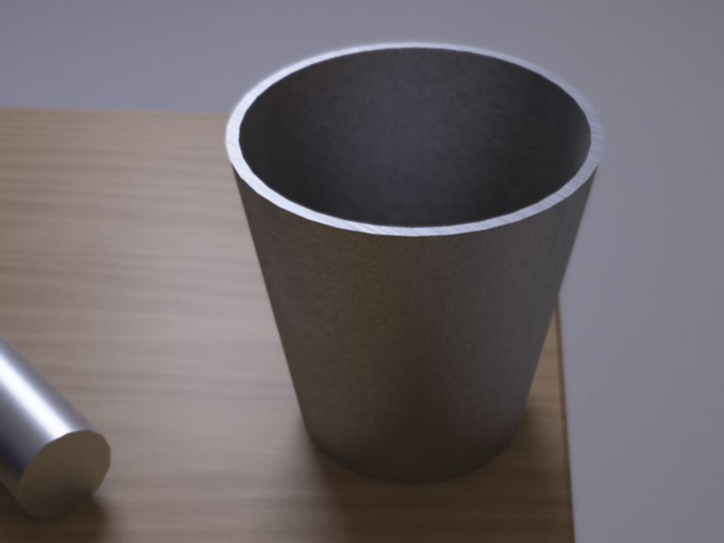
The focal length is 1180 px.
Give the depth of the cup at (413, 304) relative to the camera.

26.7 cm

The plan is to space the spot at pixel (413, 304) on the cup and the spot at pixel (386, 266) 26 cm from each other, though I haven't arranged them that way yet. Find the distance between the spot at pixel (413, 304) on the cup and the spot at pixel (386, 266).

1.3 cm

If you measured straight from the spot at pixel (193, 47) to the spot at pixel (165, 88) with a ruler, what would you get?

18.2 cm

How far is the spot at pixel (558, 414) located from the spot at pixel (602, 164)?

184.2 cm

